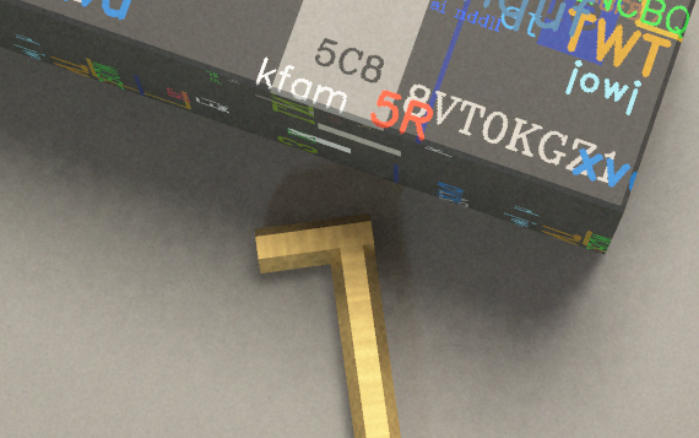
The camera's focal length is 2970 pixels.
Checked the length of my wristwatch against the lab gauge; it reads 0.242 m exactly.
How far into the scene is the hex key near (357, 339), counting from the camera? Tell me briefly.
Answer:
The hex key near (357, 339) sits 0.486 m from the camera.
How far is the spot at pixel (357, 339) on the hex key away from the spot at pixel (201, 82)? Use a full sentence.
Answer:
A straight line from the spot at pixel (357, 339) on the hex key to the spot at pixel (201, 82) would be 0.05 m long.
